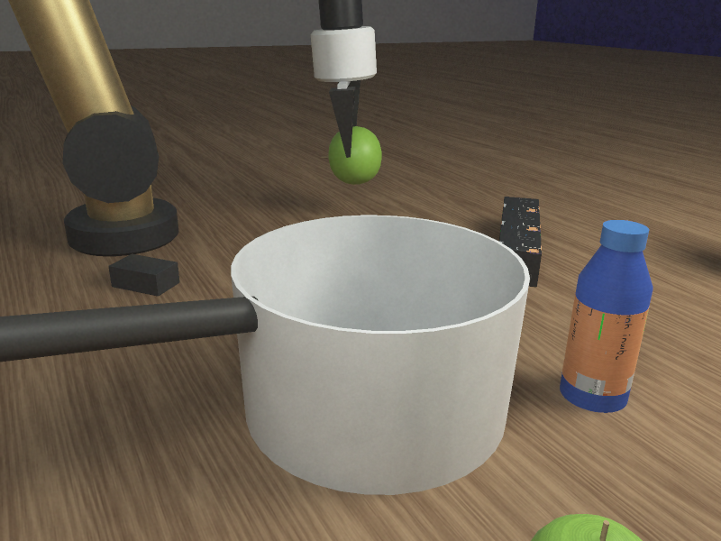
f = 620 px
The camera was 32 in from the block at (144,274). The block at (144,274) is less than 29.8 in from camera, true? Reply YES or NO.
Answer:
NO
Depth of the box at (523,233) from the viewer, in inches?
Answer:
35.8
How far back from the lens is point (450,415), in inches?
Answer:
18.9
